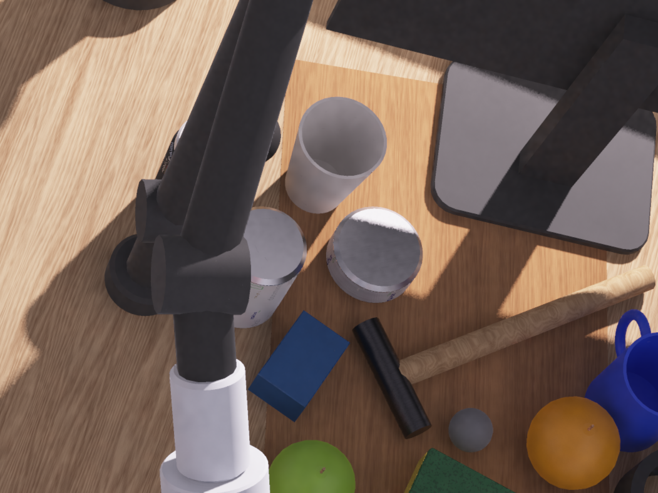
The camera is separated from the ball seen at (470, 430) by 1.9 m.
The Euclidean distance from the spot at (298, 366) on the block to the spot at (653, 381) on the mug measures 0.4 m.
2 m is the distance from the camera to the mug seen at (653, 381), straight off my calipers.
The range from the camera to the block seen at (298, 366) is 1.9 m.
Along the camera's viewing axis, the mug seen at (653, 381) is 2 m out.
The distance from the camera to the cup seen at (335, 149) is 2 m.
